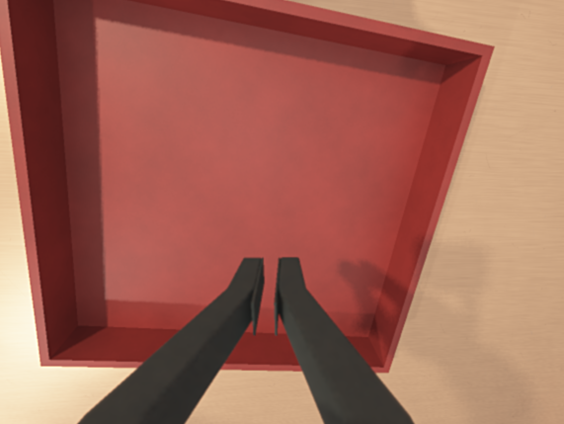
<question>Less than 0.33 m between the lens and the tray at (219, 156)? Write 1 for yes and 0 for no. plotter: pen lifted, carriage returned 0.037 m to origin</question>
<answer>1</answer>
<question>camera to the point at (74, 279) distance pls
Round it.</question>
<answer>0.25 m</answer>
